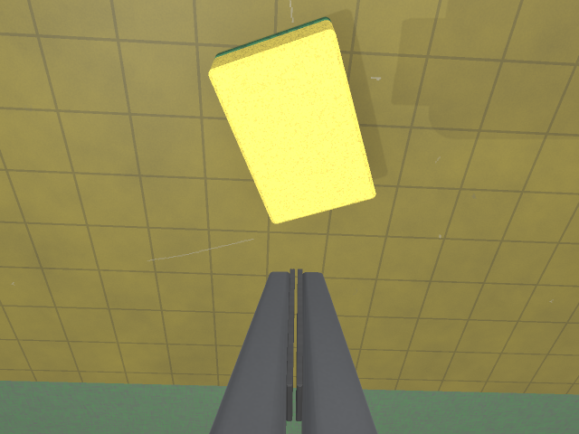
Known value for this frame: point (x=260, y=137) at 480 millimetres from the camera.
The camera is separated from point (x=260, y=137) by 480 millimetres.
